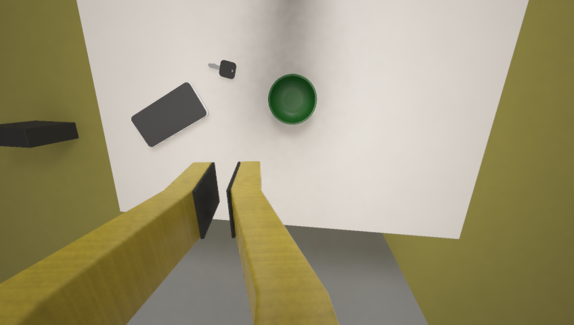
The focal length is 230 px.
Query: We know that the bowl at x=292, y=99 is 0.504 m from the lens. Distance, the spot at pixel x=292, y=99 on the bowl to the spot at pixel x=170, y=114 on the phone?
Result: 0.288 m
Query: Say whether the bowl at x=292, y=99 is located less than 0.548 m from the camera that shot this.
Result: Yes
